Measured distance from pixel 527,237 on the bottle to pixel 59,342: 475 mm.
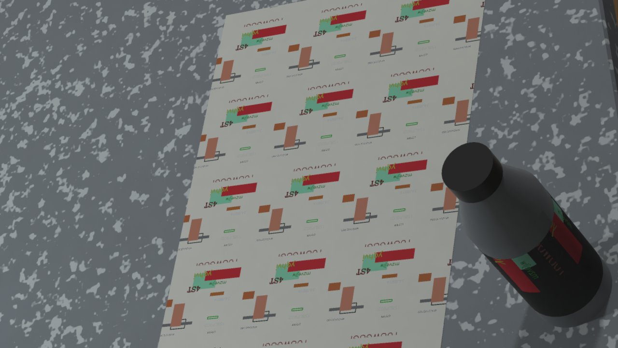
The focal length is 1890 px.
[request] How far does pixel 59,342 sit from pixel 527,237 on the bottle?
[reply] 475 mm.
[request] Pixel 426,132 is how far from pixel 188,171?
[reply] 217 mm.
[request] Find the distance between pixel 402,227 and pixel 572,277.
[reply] 190 mm.
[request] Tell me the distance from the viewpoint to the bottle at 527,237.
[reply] 1195 mm.
